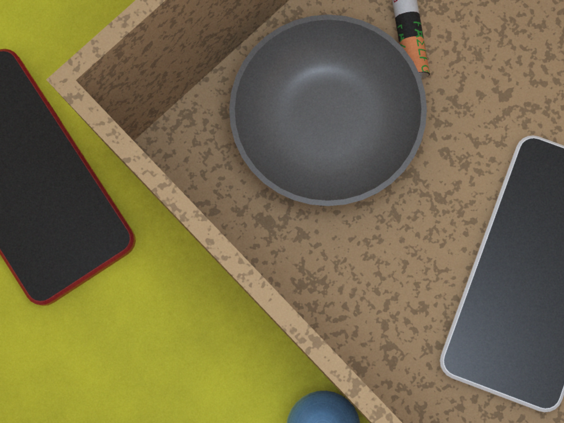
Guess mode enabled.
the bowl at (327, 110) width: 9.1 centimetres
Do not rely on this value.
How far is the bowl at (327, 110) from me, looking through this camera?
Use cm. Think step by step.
True size: about 10.8 cm
Edges: (259, 41), (396, 178)
Size in the image = sqrt((396 - 259)^2 + (178 - 41)^2) = 194 px
Focal length: about 1020 px
Depth = focal length * true size / size in the image = 1020 * 10.8 / 194 = 56.8 cm
